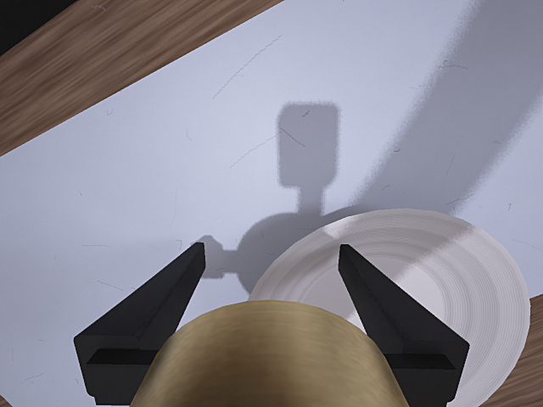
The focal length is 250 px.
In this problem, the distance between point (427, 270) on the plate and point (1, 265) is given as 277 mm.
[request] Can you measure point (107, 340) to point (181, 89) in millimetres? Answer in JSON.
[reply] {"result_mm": 119}
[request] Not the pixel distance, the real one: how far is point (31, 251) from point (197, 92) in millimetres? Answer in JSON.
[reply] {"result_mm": 148}
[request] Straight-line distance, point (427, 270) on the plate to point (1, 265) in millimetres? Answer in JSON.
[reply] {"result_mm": 277}
